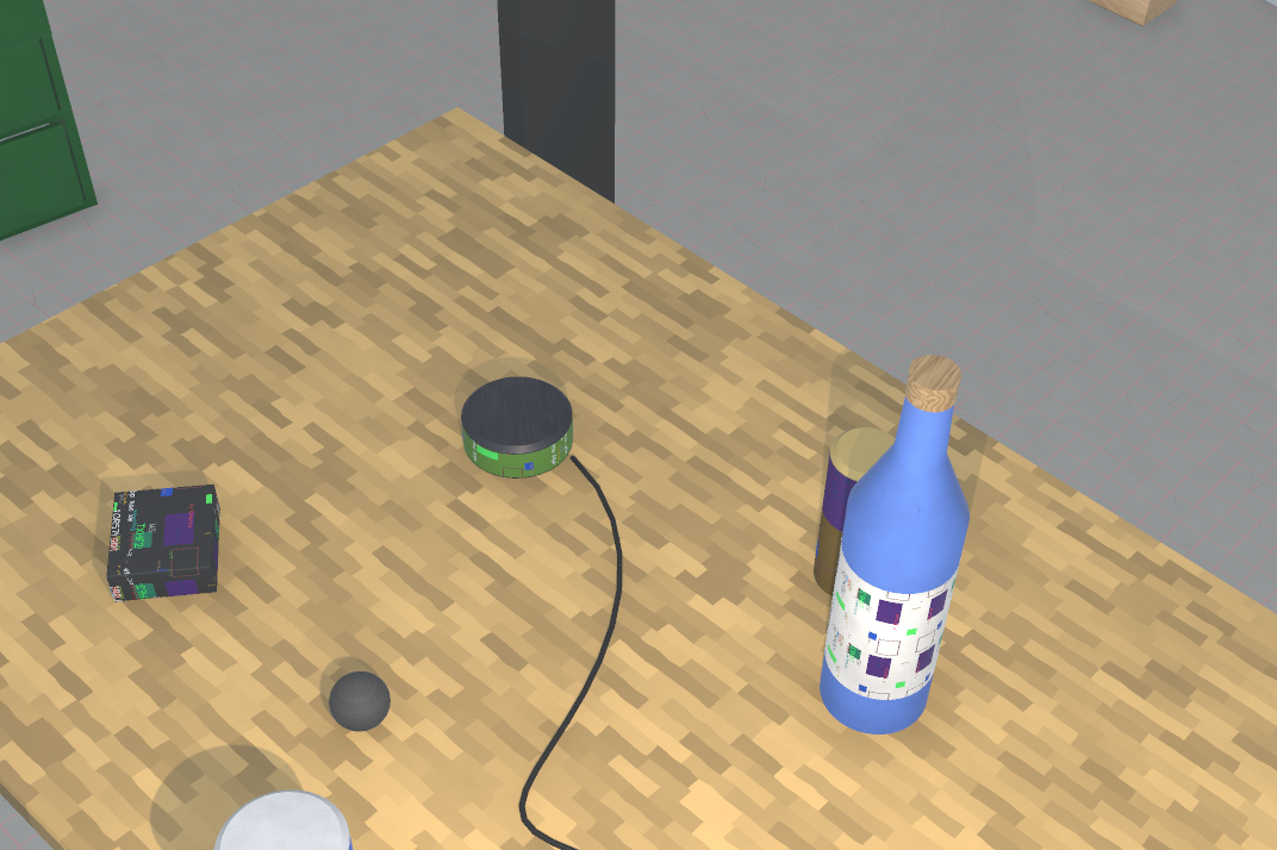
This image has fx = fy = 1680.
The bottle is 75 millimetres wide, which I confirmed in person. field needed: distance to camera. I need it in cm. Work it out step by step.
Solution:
Actual size ~ 7.5 cm (given)
Endpoints: (844, 531), (959, 557)
Size in pixels = sqrt((959 - 844)**2 + (557 - 531)**2) = 118 px
Distance = focal length * actual size / size in pixels = 1680 * 7.5 / 118 = 106.8 cm
